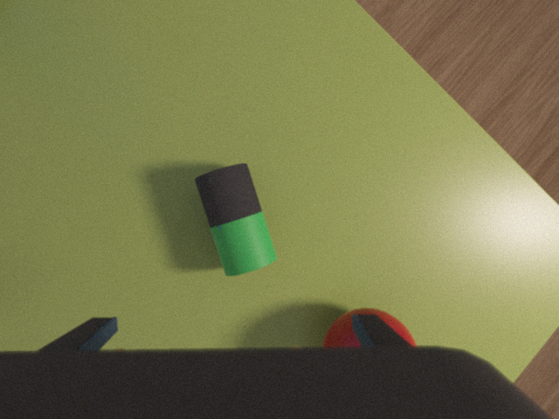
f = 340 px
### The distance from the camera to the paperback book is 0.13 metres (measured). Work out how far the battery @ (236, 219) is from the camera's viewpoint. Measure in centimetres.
19.3

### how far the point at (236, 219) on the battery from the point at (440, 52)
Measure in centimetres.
134.3

